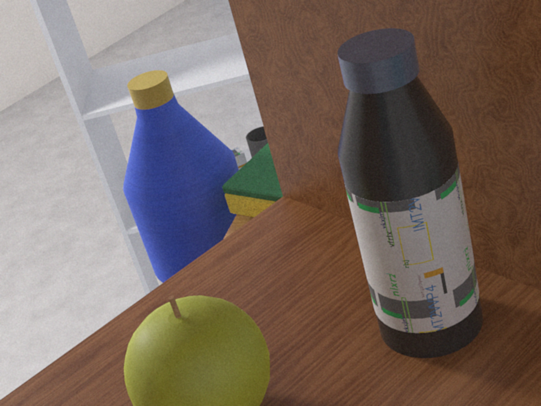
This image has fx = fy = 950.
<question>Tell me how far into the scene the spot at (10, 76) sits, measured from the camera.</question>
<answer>145.1 inches</answer>
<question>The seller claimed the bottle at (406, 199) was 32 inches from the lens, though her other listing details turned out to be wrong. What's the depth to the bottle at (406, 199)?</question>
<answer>14.8 inches</answer>
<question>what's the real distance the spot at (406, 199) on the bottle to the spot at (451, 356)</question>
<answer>3.3 inches</answer>
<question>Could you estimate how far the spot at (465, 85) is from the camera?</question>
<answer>16 inches</answer>
